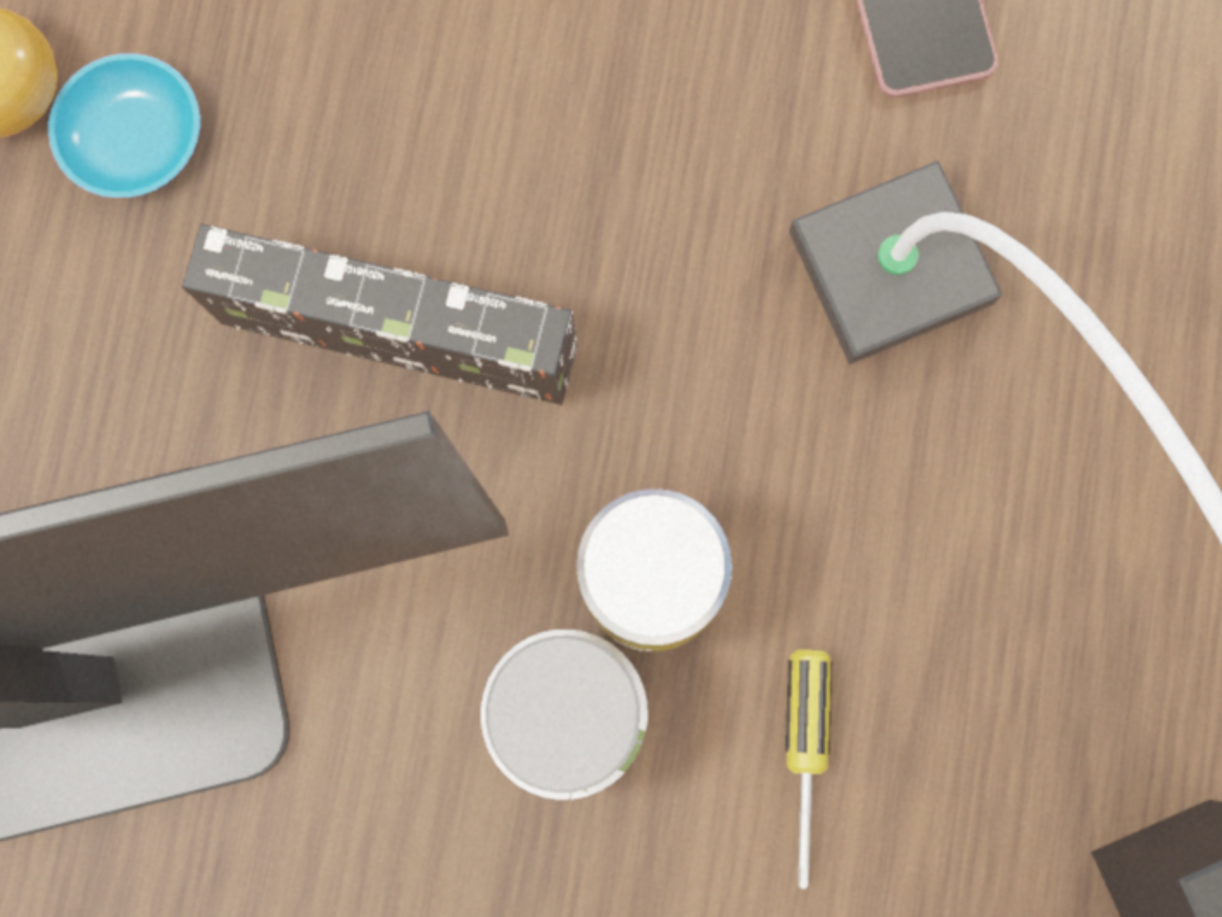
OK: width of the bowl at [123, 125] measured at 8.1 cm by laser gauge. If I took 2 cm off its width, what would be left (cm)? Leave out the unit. 6.1
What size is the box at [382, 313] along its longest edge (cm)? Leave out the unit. 20.1
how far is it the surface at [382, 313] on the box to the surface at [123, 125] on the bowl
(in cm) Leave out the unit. 22.5
